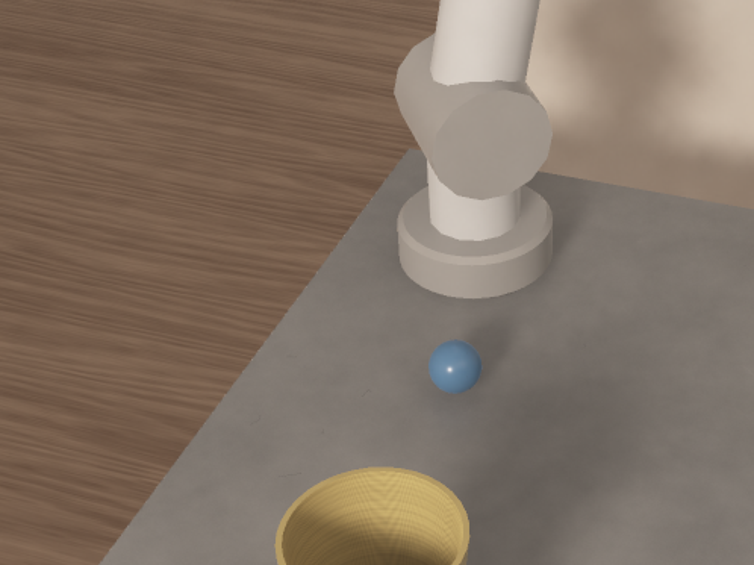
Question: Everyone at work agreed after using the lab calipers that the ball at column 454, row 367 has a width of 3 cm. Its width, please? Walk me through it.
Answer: Physical size = 3.0 cm (as stated)
Answer: 3.0 cm
